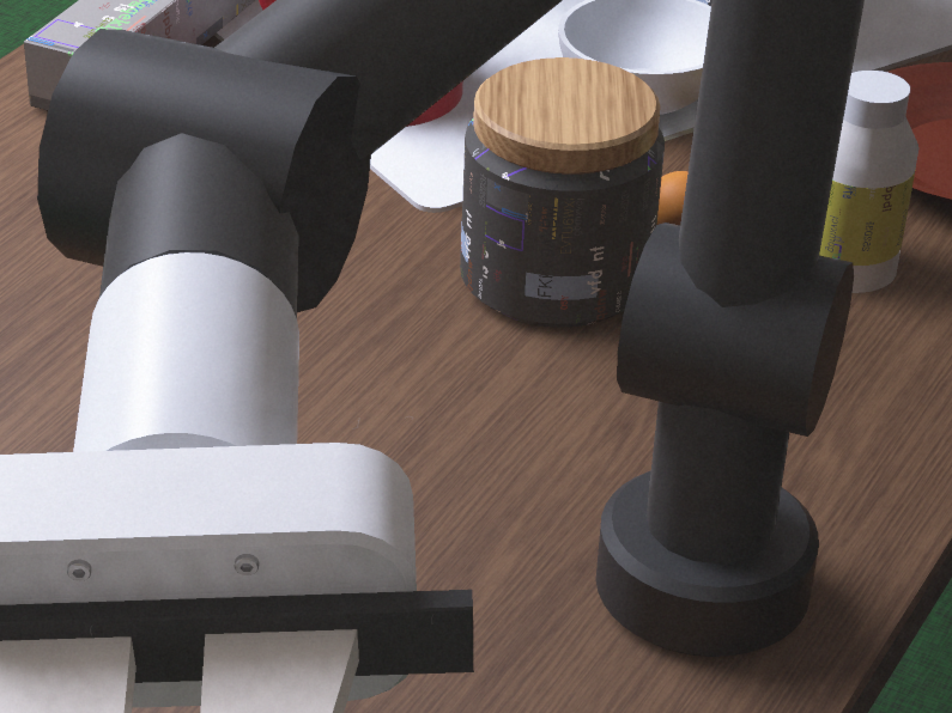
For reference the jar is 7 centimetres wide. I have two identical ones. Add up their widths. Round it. 14 centimetres
